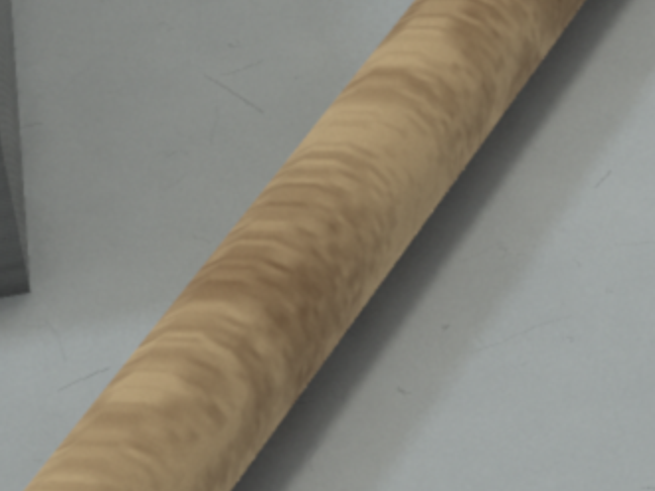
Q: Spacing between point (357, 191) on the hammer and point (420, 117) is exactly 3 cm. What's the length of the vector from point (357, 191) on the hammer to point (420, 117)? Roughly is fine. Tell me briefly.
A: The segment joining point (357, 191) on the hammer and point (420, 117) has a length of 3 cm.
